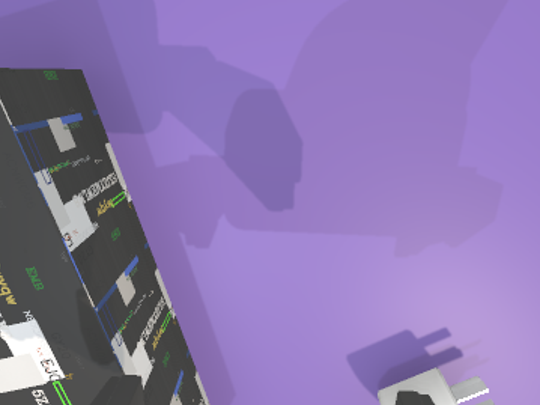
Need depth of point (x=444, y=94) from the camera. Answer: about 187mm
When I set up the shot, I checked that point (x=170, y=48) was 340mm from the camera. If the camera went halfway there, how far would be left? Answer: 170mm
